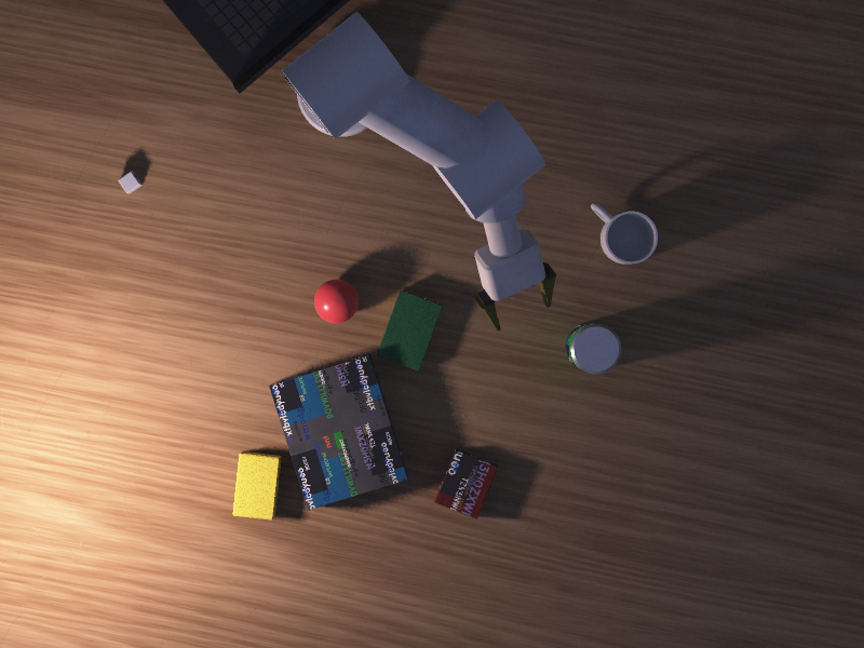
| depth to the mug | 2.7 m. |
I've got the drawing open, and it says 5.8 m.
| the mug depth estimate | 5.8 m. |
